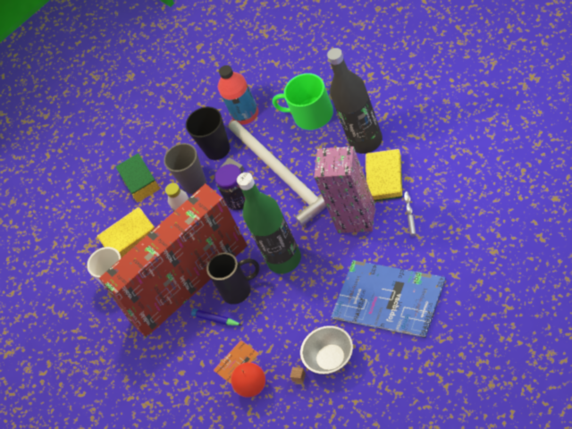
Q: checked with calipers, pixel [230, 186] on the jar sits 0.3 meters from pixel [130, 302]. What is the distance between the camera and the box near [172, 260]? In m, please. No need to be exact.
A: 2.6 meters
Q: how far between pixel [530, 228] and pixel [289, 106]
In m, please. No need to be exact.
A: 0.5 meters
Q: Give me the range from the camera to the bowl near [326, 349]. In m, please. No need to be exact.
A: 2.6 meters
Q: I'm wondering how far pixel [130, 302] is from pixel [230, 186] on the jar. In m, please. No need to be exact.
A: 0.3 meters
